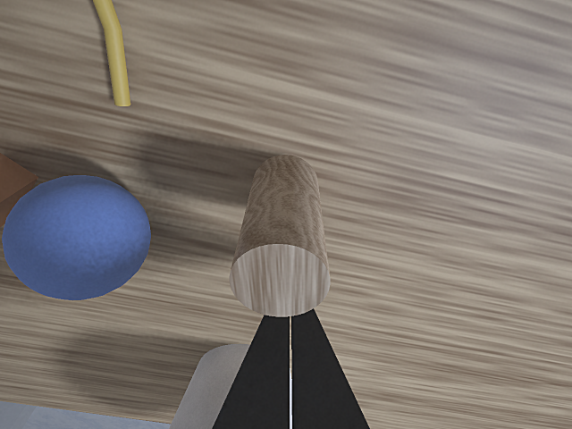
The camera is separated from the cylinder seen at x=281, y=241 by 7.2 cm.
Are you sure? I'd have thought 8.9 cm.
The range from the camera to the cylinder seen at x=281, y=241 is 7.2 cm.
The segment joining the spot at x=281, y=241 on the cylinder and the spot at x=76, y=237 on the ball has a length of 6.3 cm.
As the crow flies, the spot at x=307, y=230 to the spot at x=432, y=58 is 6.7 cm.
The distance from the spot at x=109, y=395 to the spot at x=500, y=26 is 27.8 cm.
